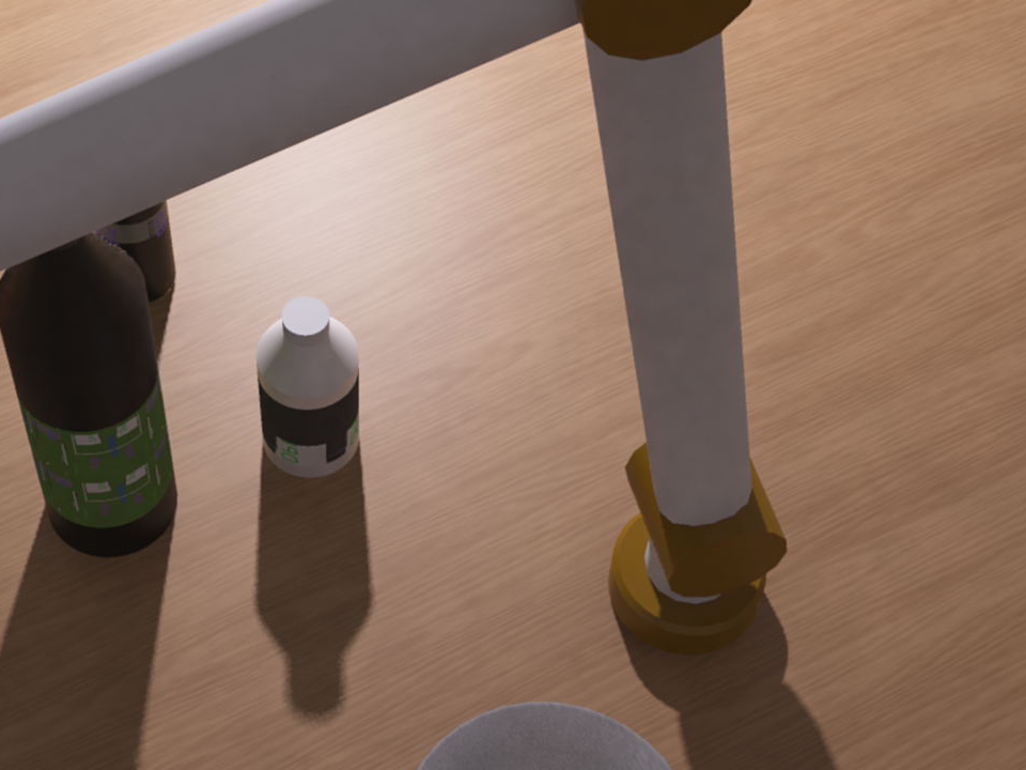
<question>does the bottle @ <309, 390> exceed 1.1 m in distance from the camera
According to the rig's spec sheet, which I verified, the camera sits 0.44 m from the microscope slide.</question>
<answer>Yes</answer>
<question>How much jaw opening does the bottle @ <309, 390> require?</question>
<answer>Approx. 0.06 m</answer>
